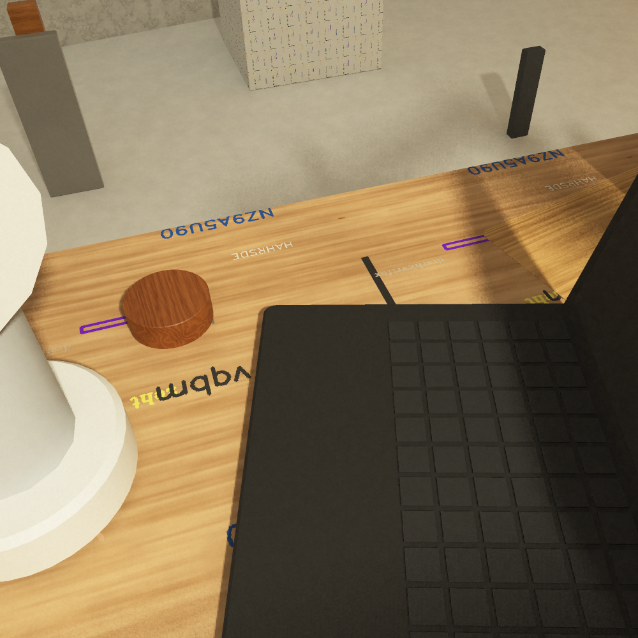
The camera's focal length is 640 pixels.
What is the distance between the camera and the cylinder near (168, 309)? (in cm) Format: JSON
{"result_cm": 41.6}
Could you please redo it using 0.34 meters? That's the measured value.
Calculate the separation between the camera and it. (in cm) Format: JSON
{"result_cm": 34}
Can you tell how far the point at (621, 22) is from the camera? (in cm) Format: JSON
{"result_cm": 232}
